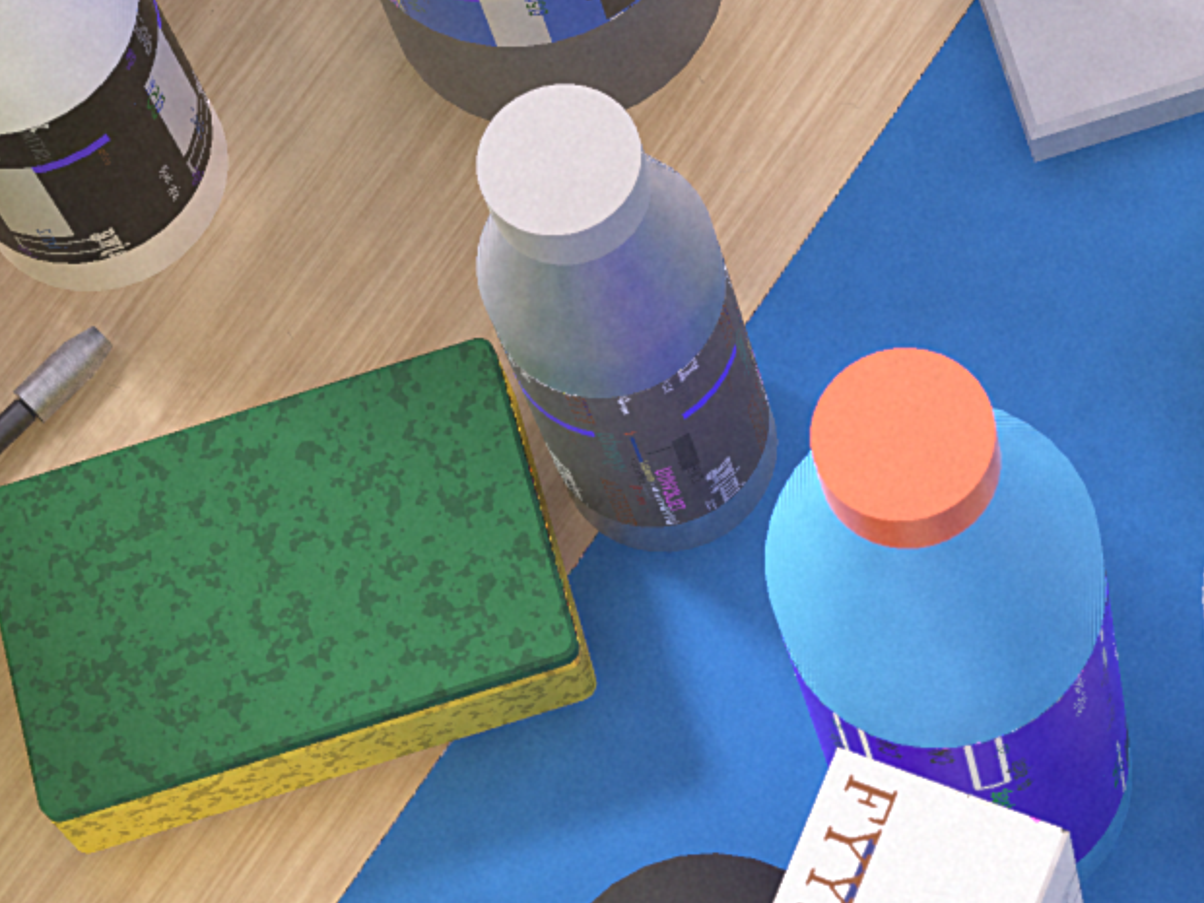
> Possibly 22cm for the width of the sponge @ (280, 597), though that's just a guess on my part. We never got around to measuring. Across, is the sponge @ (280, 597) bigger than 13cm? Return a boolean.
false
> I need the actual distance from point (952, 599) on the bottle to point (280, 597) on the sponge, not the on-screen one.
19.8cm
